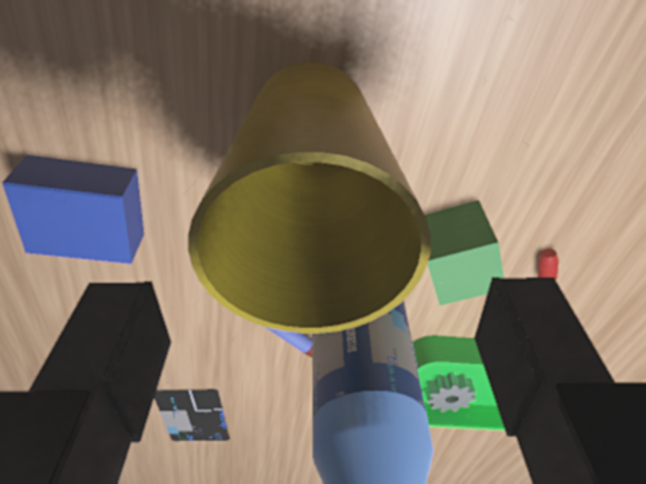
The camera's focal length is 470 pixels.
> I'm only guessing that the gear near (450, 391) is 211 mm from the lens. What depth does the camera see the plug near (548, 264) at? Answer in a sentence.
The plug near (548, 264) has a depth from the camera of 278 mm.
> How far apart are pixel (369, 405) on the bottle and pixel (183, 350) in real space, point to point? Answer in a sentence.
As the crow flies, pixel (369, 405) on the bottle to pixel (183, 350) is 189 mm.
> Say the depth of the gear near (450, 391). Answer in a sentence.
The range from the camera to the gear near (450, 391) is 358 mm.
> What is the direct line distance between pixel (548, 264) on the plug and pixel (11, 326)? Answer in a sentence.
Taking depth into account, pixel (548, 264) on the plug and pixel (11, 326) are 355 mm apart.
